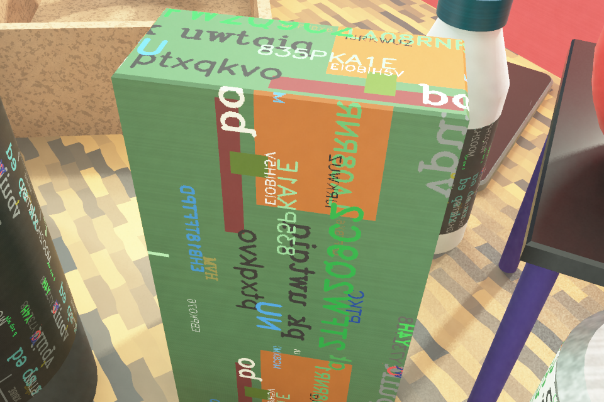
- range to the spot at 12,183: 17.4 centimeters
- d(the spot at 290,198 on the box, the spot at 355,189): 1.8 centimeters
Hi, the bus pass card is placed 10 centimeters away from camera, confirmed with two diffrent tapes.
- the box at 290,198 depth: 16.1 centimeters
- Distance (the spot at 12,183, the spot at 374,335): 12.1 centimeters
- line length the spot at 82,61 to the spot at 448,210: 22.9 centimeters
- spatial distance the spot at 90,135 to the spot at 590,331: 33.9 centimeters
